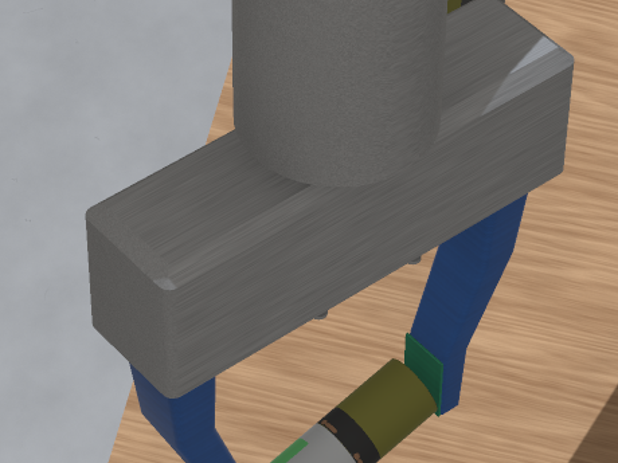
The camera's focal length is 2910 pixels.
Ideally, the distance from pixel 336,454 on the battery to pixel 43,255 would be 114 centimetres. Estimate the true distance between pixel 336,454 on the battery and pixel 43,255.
approx. 151.9 centimetres
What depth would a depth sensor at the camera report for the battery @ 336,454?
approx. 87.1 centimetres
